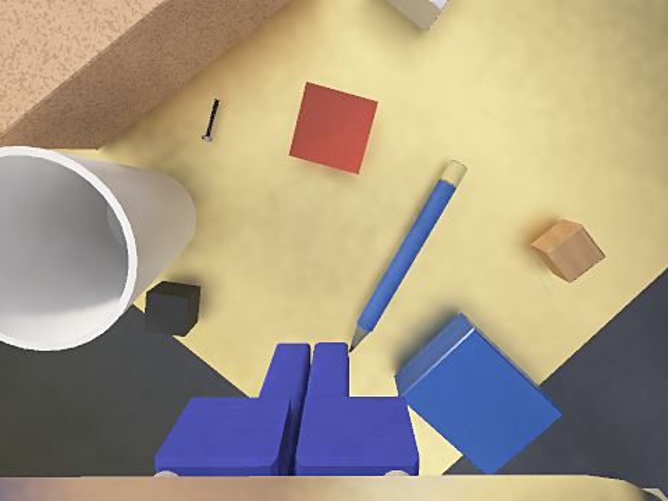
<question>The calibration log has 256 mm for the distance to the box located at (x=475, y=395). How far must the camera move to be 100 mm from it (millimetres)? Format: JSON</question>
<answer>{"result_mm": 156}</answer>
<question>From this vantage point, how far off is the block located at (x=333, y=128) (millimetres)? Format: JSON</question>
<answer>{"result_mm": 220}</answer>
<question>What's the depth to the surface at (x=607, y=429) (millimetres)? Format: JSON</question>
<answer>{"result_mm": 290}</answer>
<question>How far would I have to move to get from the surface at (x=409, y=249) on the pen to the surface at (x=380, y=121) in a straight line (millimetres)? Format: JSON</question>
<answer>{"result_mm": 74}</answer>
